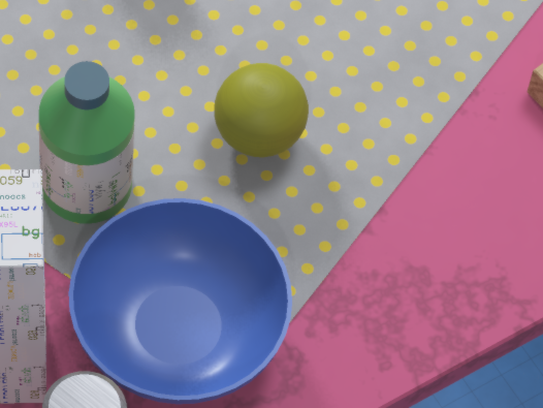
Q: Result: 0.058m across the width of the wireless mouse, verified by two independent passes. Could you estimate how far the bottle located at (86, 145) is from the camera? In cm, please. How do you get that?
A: Real size ≈ 6.4 cm
Edges: (39, 142), (133, 142)
Size in pixels = 133 - 39 = 94 px
Focal length ≈ 2650 px
Distance = focal length · real size / size in pixels = 2650 · 6.4 / 94 = 180.4 cm
